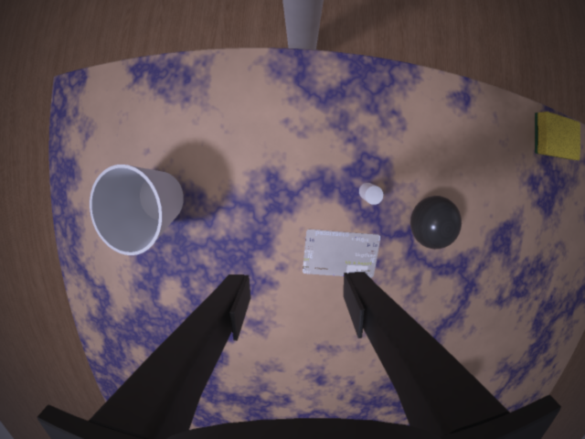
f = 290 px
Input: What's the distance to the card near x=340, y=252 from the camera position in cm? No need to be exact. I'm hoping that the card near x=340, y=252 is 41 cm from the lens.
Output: 32 cm
